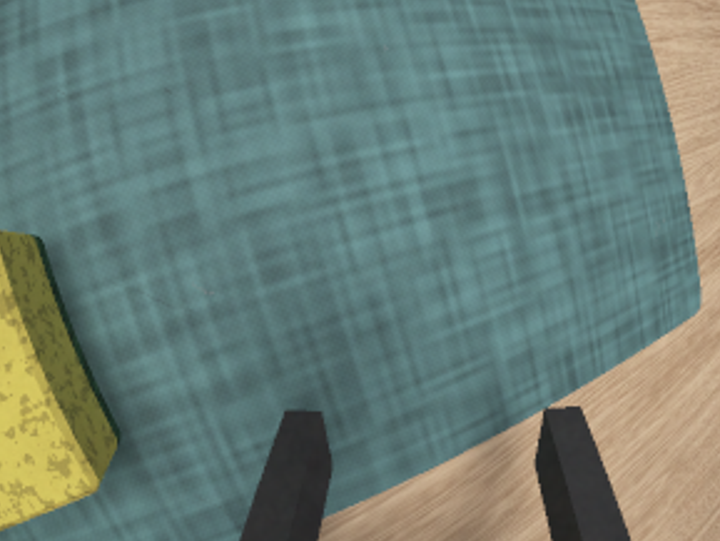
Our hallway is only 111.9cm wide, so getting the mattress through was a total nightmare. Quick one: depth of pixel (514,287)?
Roughly 18cm.

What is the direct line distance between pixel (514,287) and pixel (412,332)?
Roughly 4.8cm.

